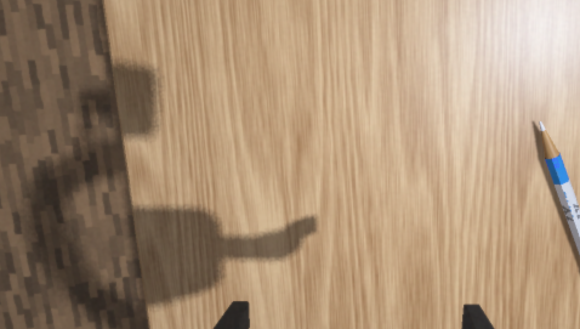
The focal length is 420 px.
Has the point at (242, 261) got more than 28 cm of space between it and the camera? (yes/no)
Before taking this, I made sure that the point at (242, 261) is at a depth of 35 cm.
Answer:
yes
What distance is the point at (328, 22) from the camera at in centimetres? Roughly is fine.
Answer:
about 29 cm
